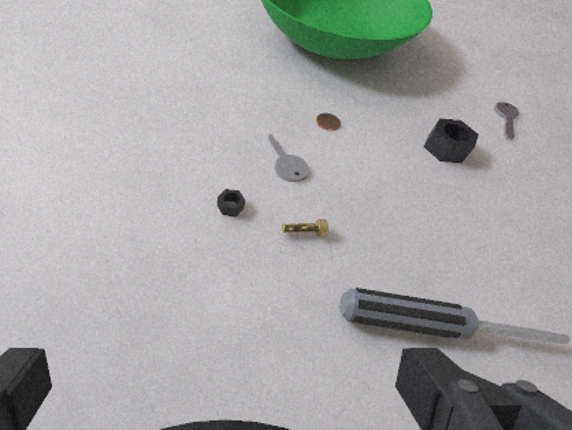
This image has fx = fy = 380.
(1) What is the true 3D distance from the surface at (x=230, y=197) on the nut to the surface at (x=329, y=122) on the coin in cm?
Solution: 12.3 cm
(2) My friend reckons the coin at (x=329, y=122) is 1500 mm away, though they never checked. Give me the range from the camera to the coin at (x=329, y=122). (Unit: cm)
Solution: 33.4 cm
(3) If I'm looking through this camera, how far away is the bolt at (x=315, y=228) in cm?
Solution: 25.1 cm
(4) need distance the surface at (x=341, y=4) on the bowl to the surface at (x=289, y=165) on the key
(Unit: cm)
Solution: 26.1 cm
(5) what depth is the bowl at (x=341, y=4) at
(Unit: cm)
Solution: 45.9 cm
